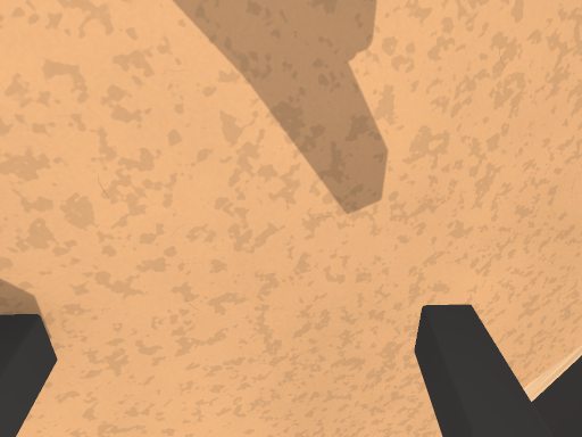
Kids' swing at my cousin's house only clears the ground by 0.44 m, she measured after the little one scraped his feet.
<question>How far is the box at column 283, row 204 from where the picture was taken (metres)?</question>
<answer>About 0.091 m</answer>
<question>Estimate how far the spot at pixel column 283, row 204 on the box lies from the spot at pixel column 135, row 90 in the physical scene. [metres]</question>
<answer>About 0.035 m</answer>
